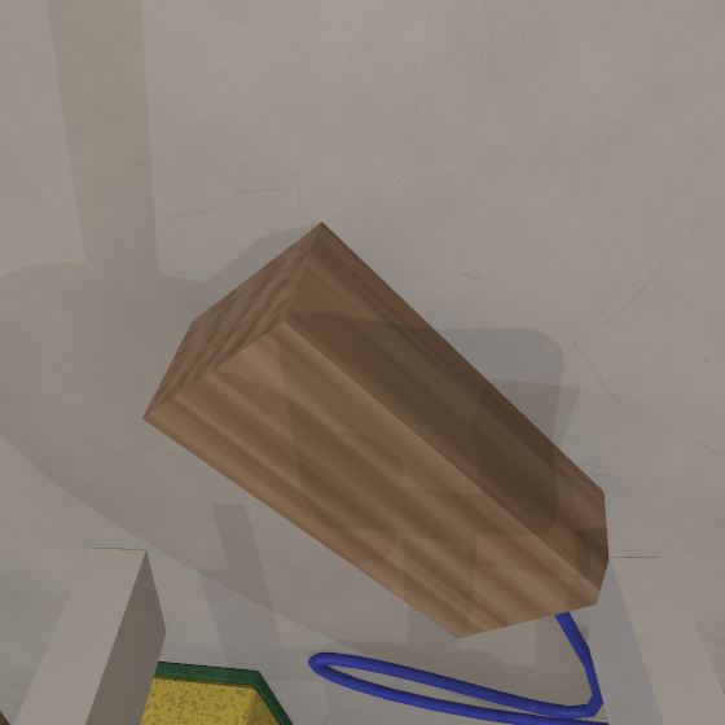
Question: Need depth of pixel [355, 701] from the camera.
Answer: approx. 313 mm

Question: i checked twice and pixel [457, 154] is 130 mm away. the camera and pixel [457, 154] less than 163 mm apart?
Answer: yes

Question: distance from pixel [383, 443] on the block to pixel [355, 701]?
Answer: approx. 216 mm

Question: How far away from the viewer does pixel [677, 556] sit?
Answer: approx. 202 mm

